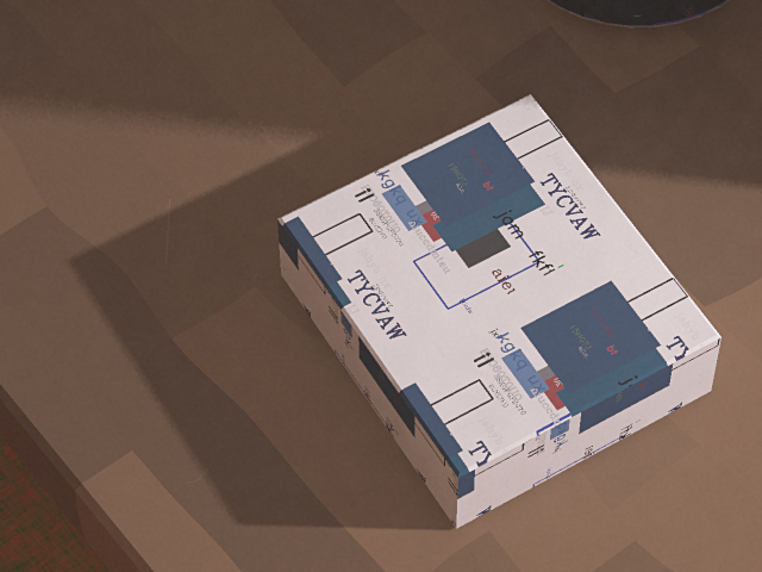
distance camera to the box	628 millimeters
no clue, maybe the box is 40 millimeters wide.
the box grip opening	76 millimeters
